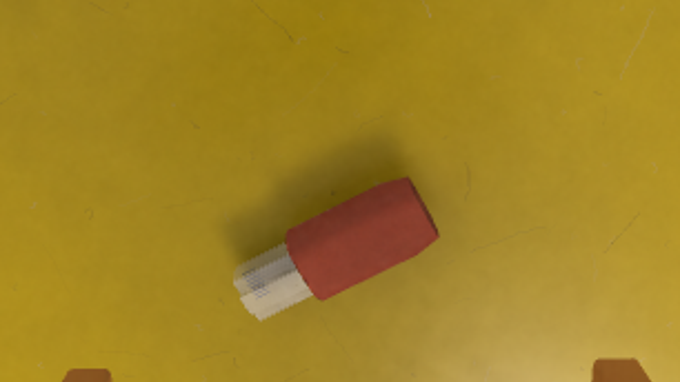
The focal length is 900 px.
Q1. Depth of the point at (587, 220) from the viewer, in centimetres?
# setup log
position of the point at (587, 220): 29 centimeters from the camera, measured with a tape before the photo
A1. 29 centimetres

